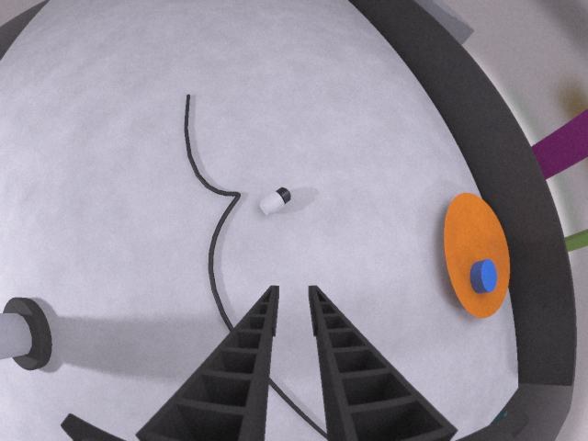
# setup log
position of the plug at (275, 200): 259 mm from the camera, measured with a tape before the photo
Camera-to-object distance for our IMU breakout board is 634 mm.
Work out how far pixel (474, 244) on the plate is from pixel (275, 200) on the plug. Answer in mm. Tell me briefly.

Straight line: 357 mm.

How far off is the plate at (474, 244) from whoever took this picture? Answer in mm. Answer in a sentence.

The camera is 349 mm from the plate at (474, 244).

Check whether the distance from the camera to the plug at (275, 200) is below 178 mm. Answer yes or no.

no

